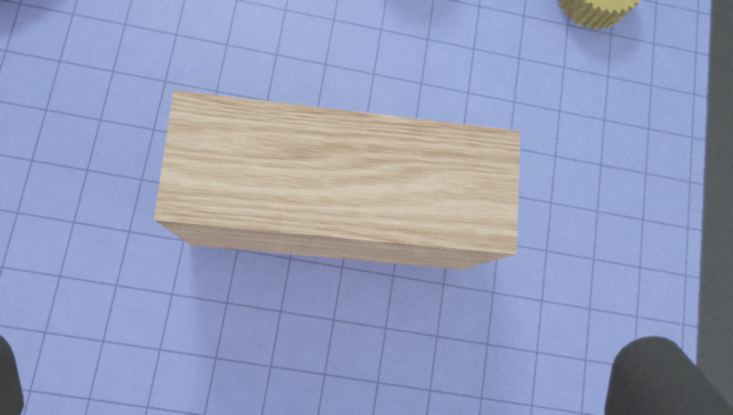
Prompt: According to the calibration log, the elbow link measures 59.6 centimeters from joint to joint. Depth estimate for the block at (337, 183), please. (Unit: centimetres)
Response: 24.5 centimeters

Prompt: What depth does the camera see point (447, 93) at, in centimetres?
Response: 34.7 centimeters

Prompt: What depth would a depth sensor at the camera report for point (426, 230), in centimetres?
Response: 24.6 centimeters

